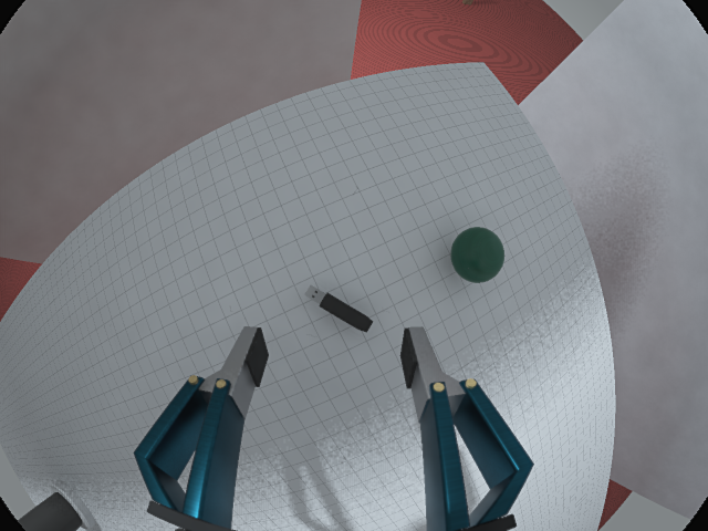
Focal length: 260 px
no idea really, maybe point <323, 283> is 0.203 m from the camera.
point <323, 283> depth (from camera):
0.18 m.
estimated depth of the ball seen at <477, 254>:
0.155 m.
